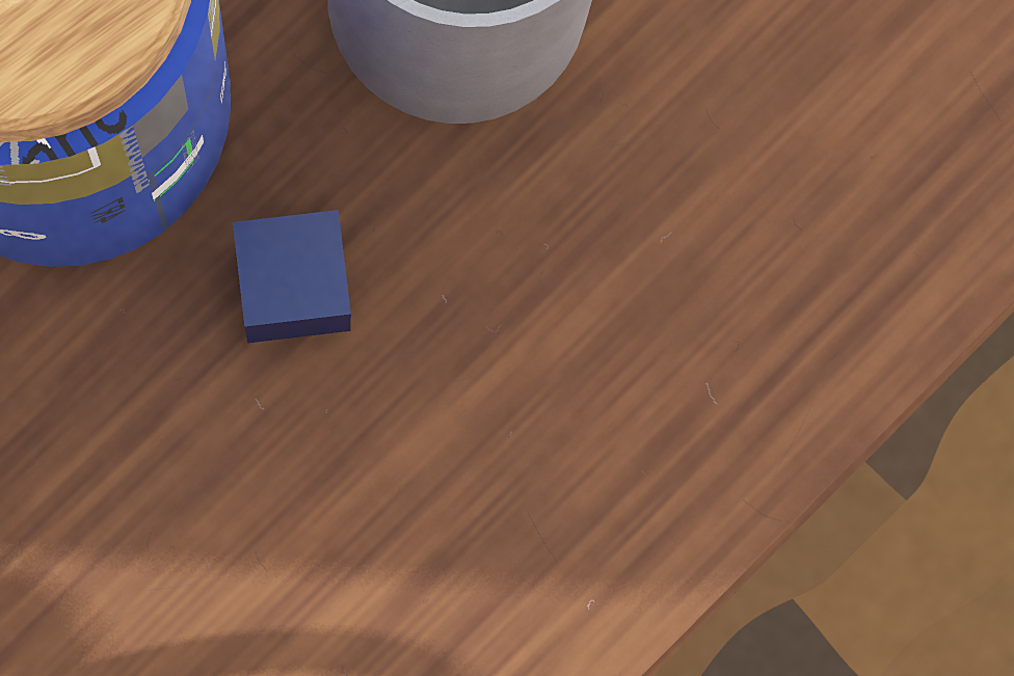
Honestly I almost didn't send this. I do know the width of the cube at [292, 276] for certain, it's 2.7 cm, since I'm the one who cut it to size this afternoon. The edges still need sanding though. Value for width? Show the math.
True size ≈ 2.7 cm (as stated)
No estimate is needed, so the answer is 2.7 cm.
